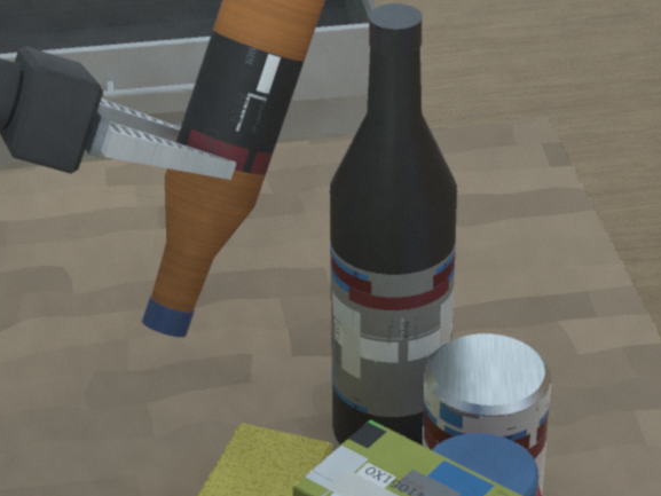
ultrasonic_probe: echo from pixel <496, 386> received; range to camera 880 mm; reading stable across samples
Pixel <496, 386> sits 880 mm from the camera.
